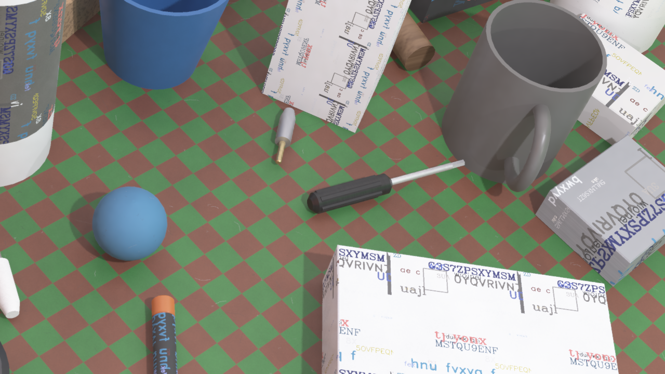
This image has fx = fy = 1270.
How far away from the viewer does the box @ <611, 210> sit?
Approximately 820 mm.
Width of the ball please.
It's about 42 mm across.
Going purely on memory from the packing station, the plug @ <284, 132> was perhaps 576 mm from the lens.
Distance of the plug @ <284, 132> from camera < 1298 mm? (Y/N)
Y.
